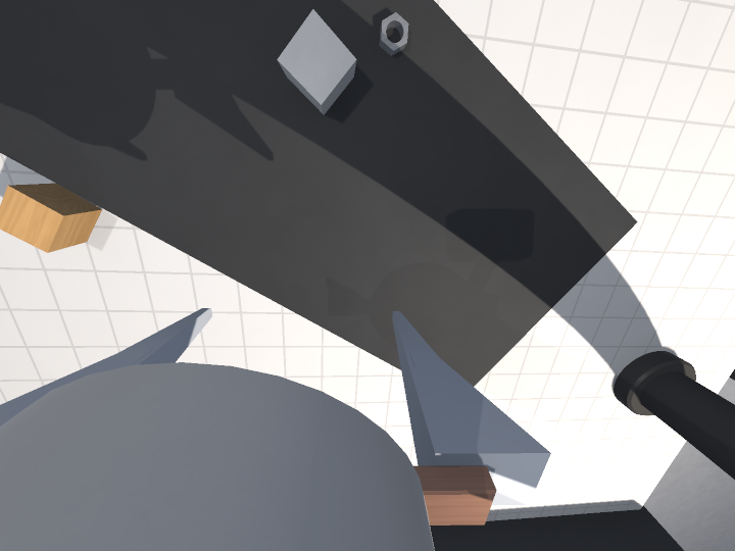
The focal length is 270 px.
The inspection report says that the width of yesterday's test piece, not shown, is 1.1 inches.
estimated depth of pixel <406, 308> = 11.4 inches
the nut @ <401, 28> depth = 7.8 inches
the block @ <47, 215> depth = 7.7 inches
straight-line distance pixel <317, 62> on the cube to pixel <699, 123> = 13.7 inches
